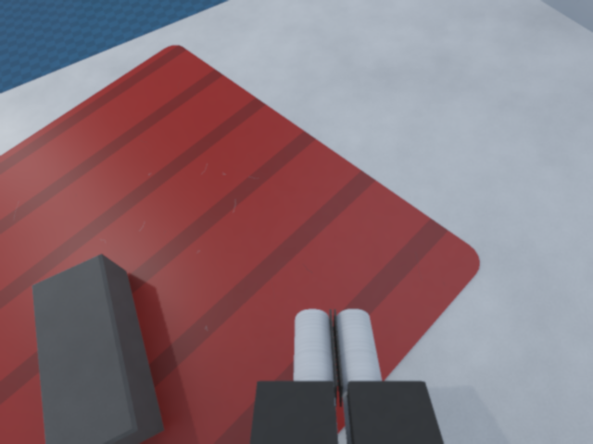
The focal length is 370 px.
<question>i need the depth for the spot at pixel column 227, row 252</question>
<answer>0.222 m.</answer>
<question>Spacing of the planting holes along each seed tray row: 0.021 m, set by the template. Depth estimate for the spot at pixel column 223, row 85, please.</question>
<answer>0.295 m.</answer>
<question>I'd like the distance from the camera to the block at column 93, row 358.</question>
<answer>0.172 m.</answer>
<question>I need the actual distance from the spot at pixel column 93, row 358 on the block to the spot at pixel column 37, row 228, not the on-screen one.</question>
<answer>0.126 m.</answer>
